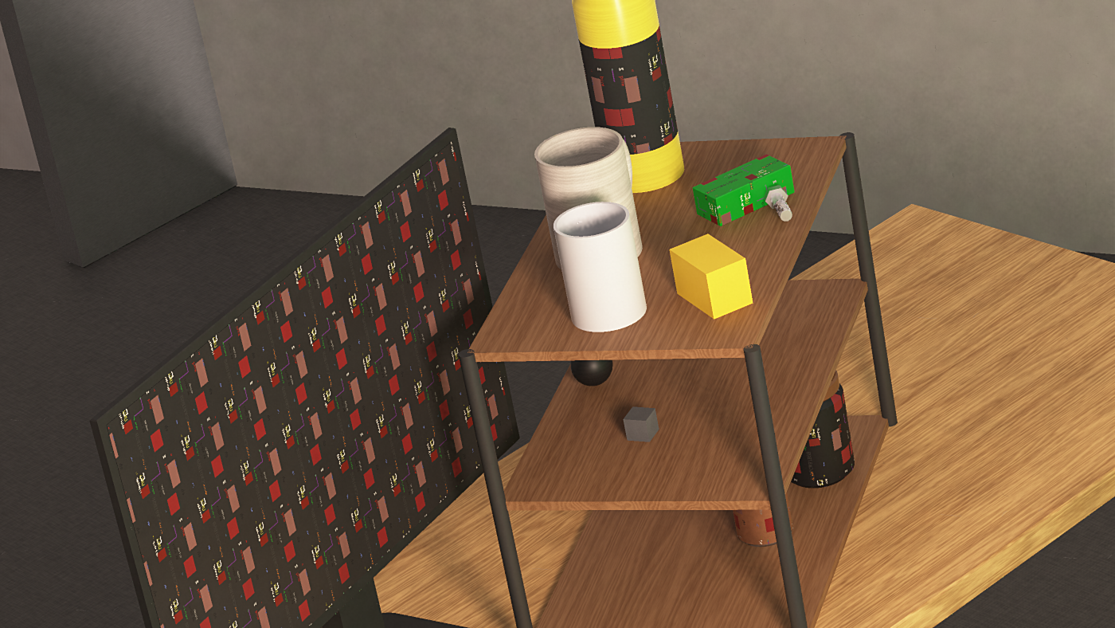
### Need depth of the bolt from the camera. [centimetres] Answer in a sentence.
The range from the camera to the bolt is 332 centimetres.

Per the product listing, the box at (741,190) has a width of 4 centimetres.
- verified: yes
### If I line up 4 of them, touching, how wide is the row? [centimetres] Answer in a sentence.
That comes to 16 centimetres.

